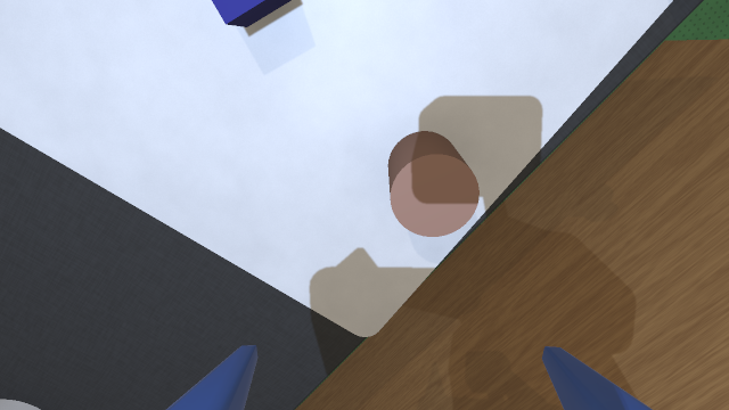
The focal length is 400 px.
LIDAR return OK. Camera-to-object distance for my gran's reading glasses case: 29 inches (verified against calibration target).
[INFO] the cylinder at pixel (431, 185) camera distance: 8 inches
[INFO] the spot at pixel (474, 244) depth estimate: 36 inches
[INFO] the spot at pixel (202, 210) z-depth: 11 inches
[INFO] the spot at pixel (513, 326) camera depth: 25 inches
